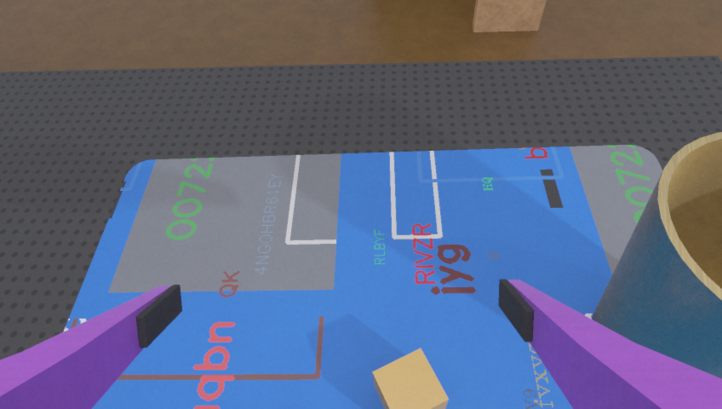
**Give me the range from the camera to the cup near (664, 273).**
6.1 inches

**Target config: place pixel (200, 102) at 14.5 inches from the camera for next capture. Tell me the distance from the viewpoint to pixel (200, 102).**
14.4 inches

